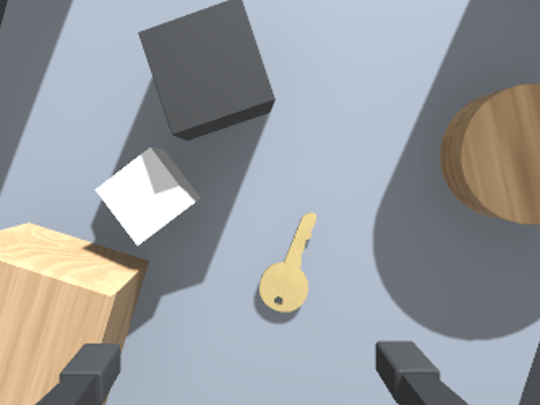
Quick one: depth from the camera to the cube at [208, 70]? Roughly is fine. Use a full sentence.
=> The distance between the lens and the cube at [208, 70] is 15 centimeters.
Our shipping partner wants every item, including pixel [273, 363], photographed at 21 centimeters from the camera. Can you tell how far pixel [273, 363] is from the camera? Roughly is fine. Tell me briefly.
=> Pixel [273, 363] is at a depth of 20 centimeters.
